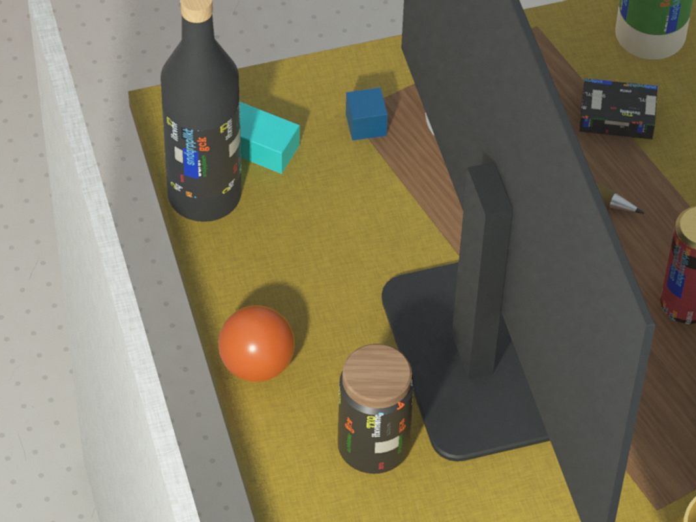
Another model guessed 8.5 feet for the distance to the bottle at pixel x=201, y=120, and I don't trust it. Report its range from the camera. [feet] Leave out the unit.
8.4
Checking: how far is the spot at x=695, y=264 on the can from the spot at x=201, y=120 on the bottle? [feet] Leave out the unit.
1.6
